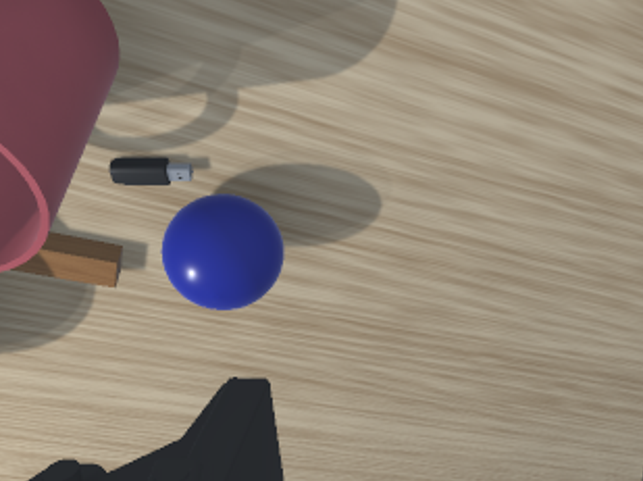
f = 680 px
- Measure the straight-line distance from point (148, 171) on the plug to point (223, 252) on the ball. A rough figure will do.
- 6cm
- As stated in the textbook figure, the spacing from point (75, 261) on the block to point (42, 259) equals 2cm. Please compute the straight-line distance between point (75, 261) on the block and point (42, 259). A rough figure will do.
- 2cm
